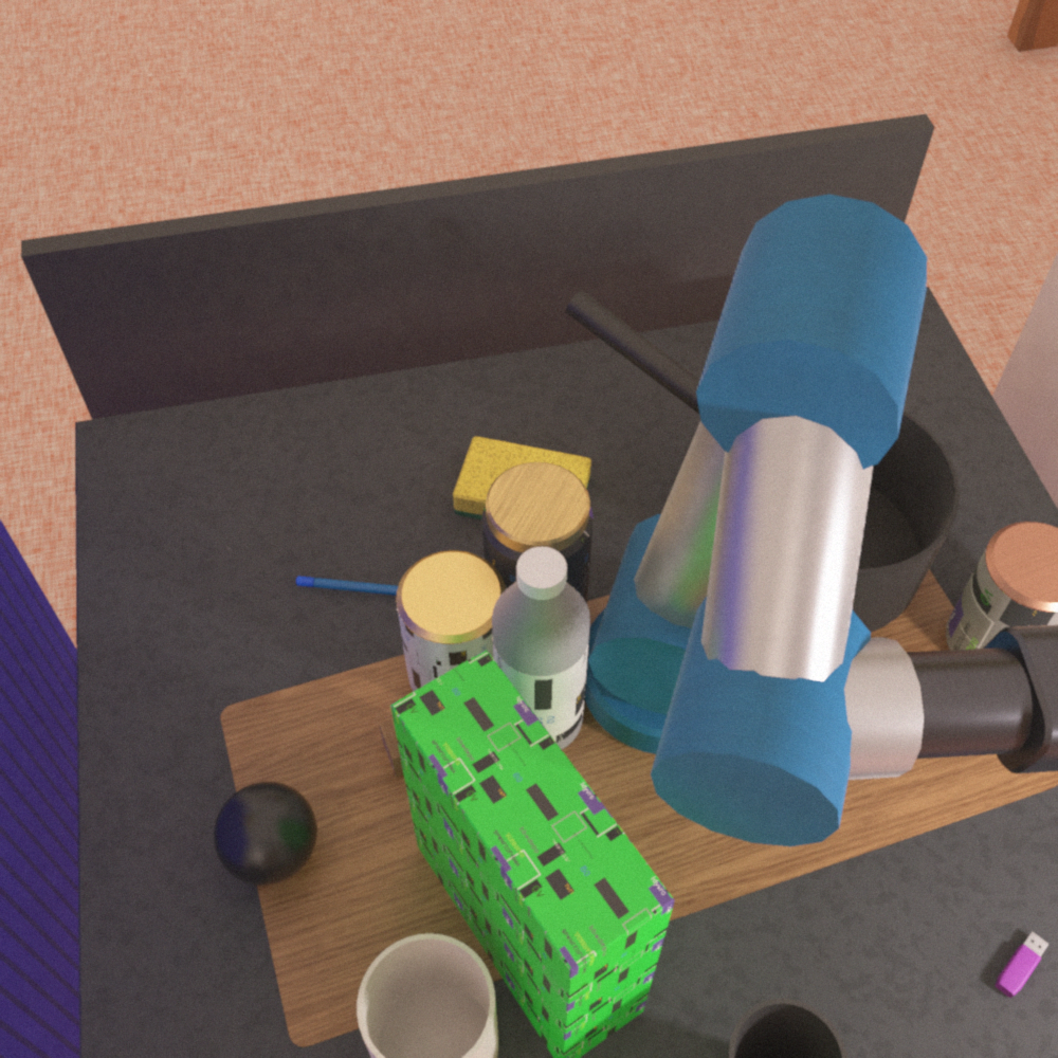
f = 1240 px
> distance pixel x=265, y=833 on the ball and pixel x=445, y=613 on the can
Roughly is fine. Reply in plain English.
The distance is about 18 centimetres.
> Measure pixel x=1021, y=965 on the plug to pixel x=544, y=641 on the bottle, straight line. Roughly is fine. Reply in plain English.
About 37 centimetres.
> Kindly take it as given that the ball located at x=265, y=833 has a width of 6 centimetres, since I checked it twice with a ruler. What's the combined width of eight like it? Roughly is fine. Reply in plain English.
That would be 48 centimetres.
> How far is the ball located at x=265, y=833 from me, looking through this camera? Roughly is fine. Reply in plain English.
The depth is 73 centimetres.
